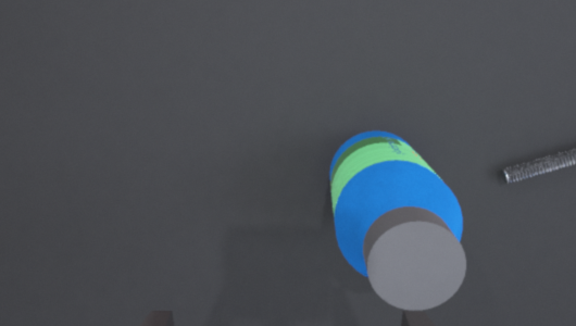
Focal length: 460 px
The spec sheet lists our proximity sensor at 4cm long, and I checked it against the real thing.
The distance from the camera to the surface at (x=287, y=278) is 26cm.
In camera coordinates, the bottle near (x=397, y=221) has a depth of 14cm.
